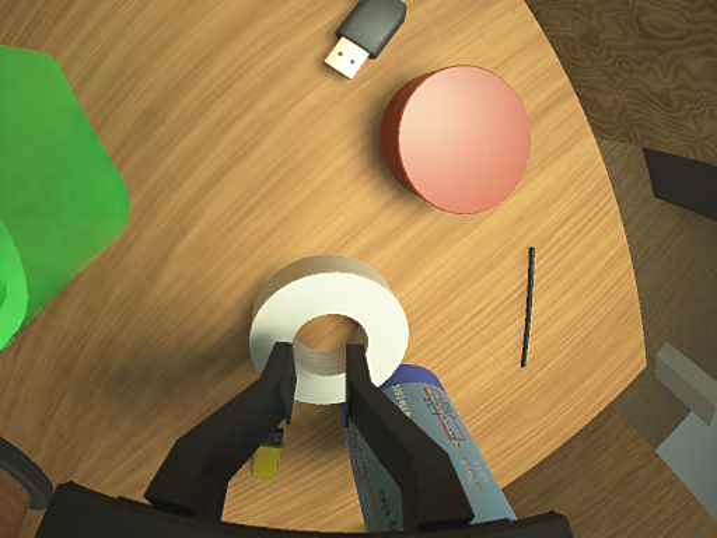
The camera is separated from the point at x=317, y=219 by 0.14 m.
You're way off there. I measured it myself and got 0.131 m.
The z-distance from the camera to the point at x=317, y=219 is 0.131 m.
